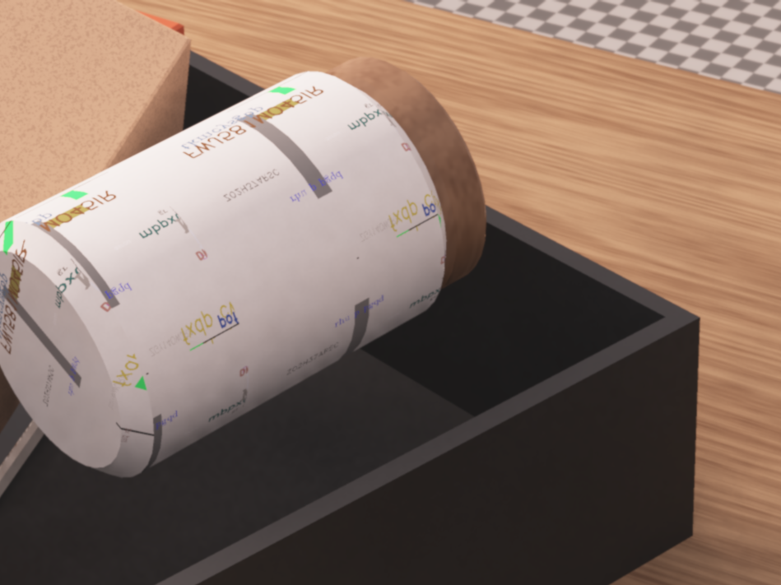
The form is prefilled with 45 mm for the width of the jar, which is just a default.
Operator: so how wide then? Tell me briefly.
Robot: My estimate is 74 mm.
